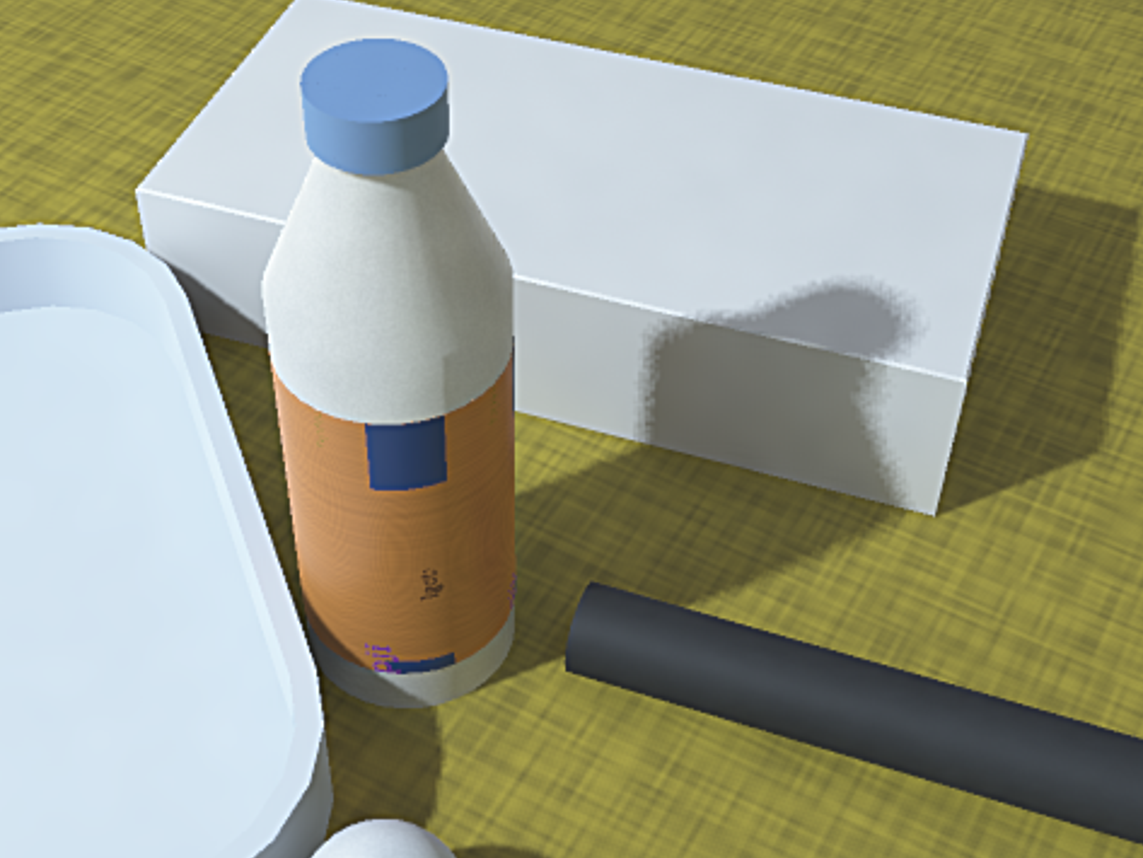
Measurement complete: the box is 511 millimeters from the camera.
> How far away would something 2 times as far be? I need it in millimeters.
1022 millimeters.
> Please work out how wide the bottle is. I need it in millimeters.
54 millimeters.
